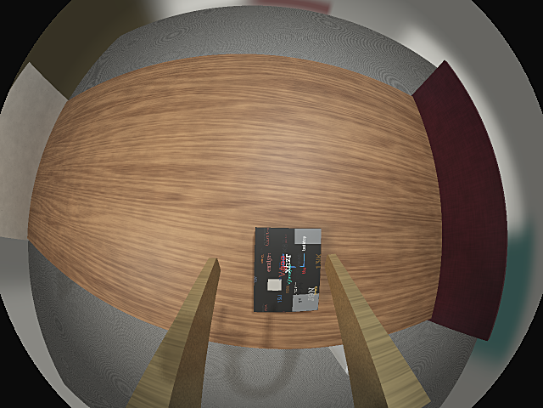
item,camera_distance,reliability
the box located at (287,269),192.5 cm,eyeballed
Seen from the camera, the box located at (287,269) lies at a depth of 31.3 cm.
